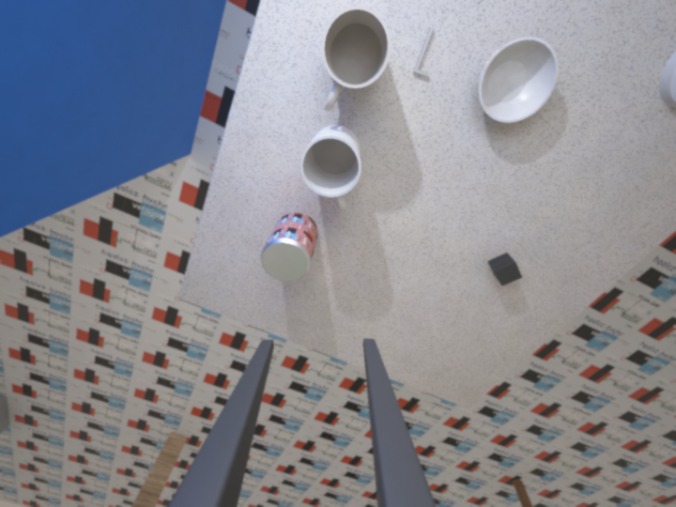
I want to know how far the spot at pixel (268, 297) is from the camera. 61.9 cm
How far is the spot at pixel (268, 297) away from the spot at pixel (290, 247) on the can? 22.1 cm
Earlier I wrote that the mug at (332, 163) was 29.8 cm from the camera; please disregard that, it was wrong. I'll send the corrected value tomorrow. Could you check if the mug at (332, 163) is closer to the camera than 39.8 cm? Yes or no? no
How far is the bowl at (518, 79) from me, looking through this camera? 41.2 cm
